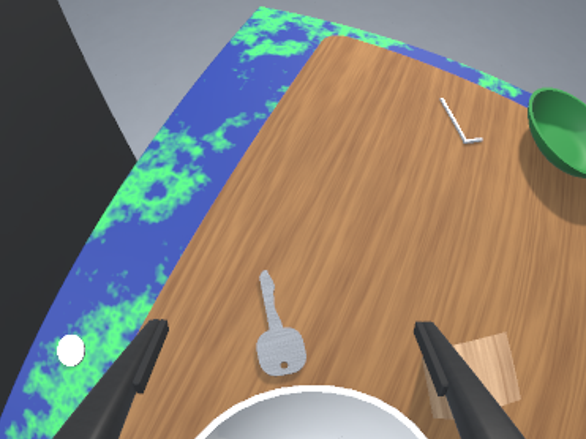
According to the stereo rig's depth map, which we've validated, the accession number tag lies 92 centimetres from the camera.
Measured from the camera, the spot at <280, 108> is 27 centimetres away.
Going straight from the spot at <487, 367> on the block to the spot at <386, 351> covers 6 centimetres.
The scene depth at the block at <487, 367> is 16 centimetres.
